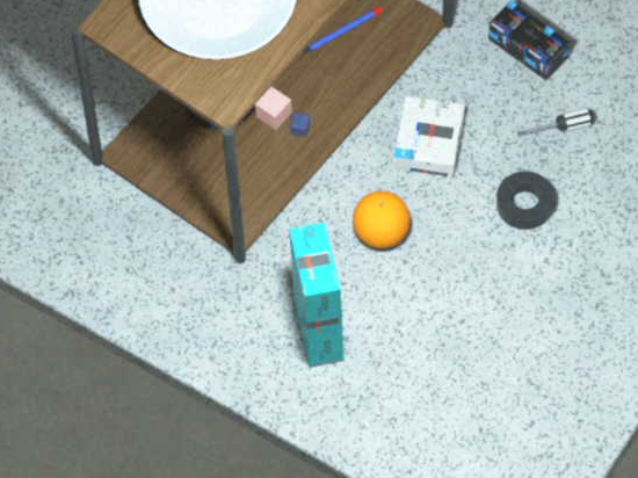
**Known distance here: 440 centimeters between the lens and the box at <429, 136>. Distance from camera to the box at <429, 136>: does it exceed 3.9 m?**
Yes

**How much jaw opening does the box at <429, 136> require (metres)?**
0.07 m

